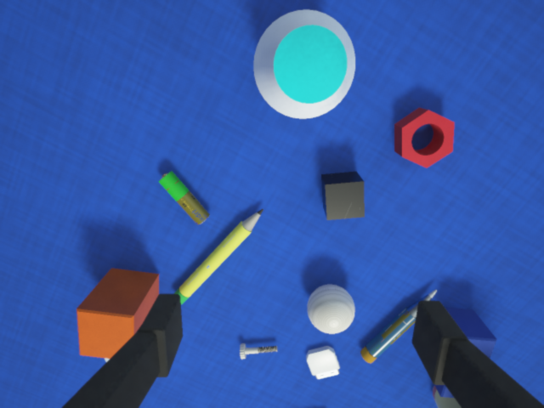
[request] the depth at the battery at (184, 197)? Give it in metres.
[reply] about 0.3 m
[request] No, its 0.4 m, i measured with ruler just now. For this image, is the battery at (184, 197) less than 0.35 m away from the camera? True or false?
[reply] false
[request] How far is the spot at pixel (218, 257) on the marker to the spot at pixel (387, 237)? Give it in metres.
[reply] about 0.2 m
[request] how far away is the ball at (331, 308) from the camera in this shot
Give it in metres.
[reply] about 0.41 m
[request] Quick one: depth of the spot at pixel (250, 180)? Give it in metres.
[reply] about 0.41 m
